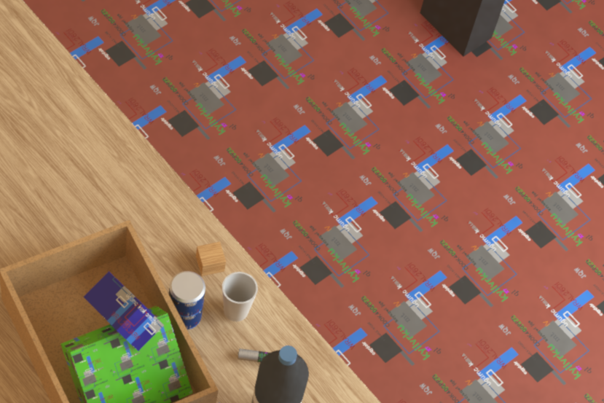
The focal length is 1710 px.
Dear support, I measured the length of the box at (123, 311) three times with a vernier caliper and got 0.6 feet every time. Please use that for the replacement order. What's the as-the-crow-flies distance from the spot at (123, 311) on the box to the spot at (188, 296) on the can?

I get 0.6 feet.

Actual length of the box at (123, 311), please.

That's given as 0.6 feet.

